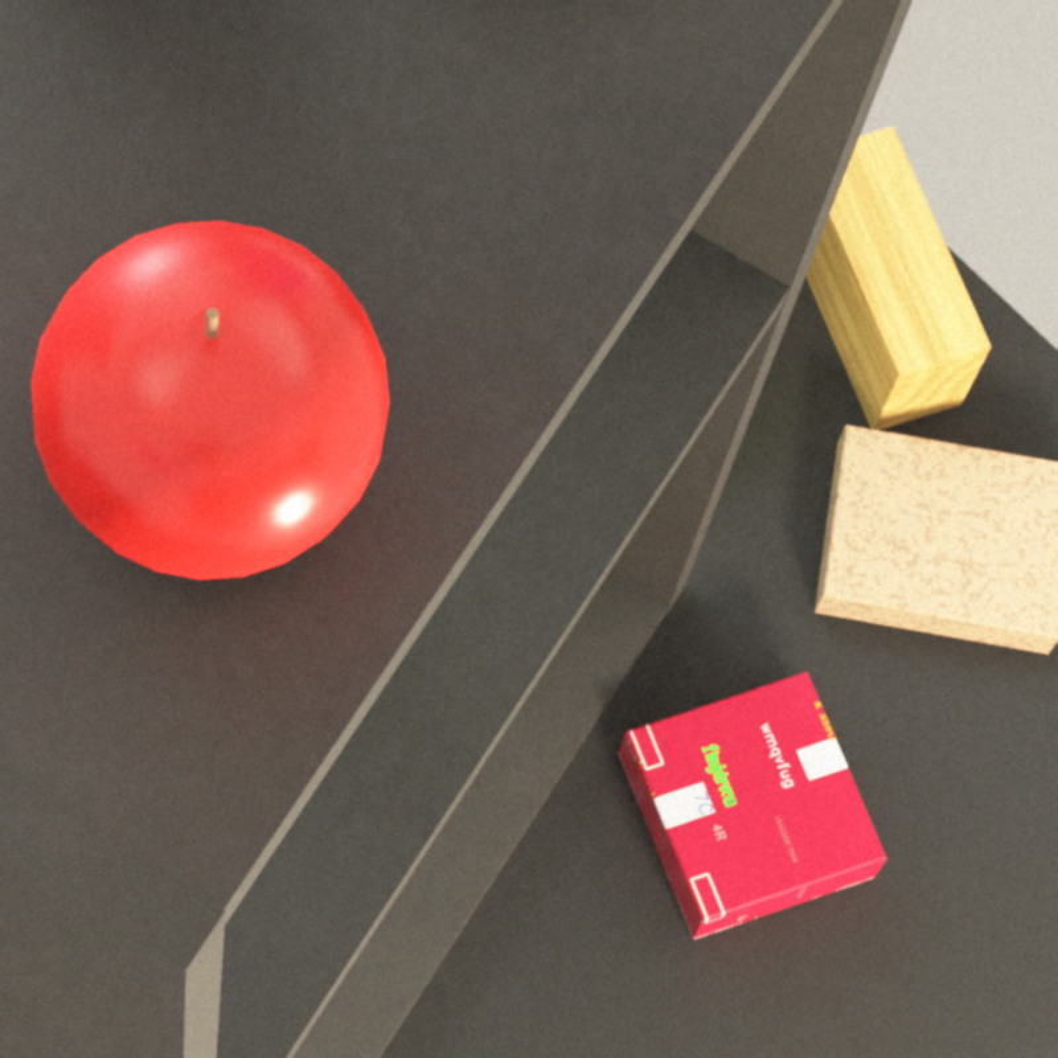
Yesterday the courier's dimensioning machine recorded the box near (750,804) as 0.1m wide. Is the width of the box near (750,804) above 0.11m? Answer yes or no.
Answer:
No.
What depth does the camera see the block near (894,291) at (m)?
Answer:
Approximately 1.84m.
